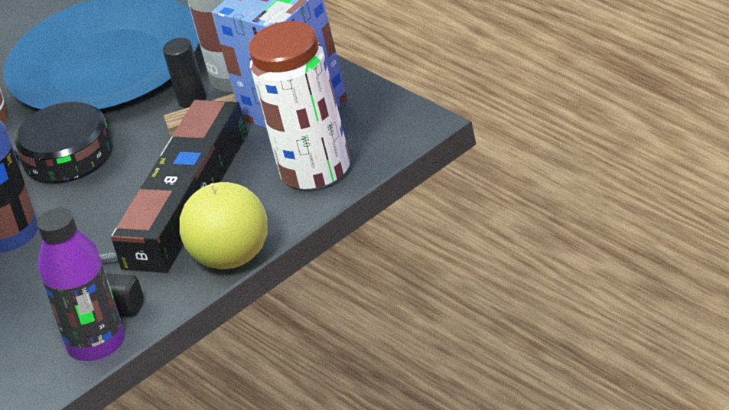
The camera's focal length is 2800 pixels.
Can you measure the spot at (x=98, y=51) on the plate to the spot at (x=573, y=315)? roughly 0.82 m
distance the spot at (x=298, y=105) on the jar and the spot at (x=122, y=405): roughly 1 m
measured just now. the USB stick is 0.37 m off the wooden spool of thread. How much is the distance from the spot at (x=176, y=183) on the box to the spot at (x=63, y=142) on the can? roughly 0.15 m
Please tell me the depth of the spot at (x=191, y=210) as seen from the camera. roughly 2.37 m
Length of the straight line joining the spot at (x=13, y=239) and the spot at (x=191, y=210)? roughly 0.2 m
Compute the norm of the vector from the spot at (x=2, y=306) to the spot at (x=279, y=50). roughly 0.33 m
